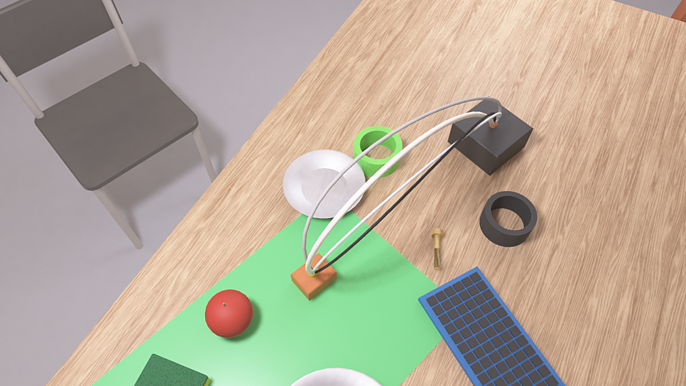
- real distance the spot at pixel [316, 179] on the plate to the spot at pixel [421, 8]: 61.6 cm
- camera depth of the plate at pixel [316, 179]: 107.1 cm
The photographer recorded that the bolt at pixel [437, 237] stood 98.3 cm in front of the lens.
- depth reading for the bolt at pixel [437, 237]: 98.3 cm
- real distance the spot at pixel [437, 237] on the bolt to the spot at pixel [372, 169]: 19.4 cm
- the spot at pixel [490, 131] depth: 105.6 cm
